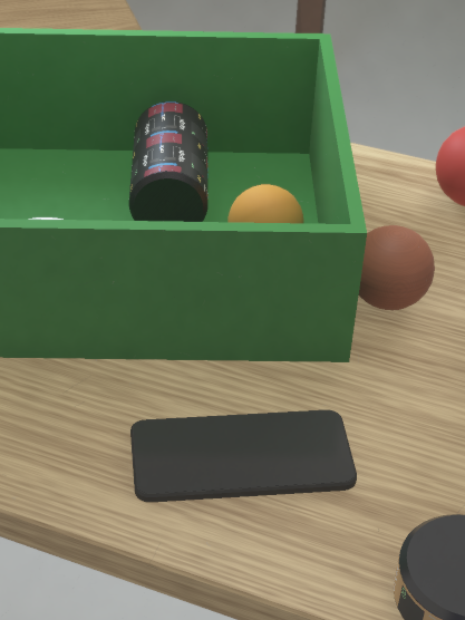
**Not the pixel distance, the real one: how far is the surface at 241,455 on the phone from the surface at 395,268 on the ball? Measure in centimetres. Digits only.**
20

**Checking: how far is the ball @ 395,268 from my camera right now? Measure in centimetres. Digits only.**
88.3

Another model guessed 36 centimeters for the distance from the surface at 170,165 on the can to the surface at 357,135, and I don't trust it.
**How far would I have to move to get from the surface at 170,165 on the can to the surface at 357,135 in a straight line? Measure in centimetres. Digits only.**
200

